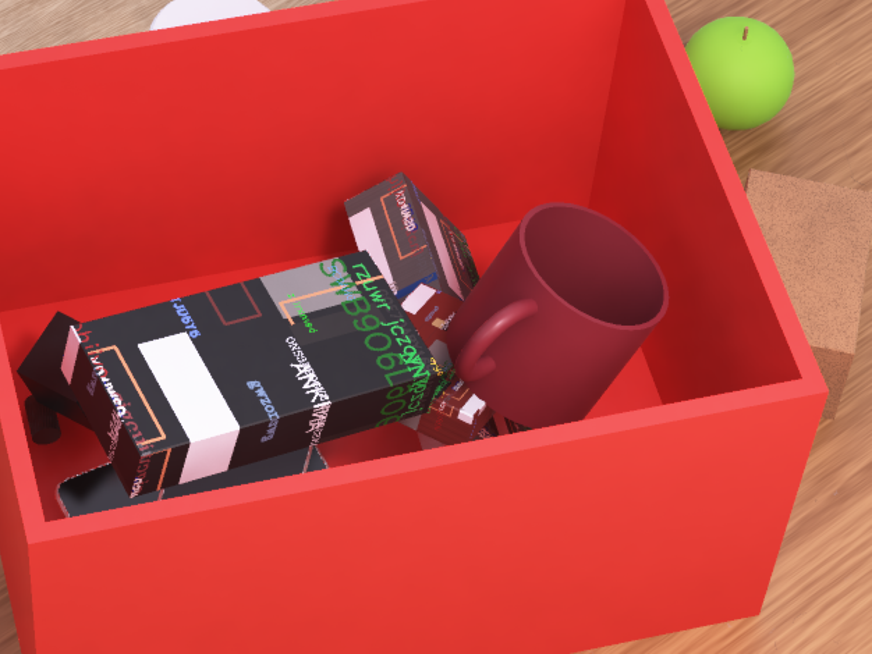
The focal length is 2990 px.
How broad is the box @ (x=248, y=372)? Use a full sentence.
The physical width of the box @ (x=248, y=372) comes out to 0.3 ft.
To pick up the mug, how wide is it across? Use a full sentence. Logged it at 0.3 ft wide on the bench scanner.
Width-wise, the mug comes in at 0.3 ft.
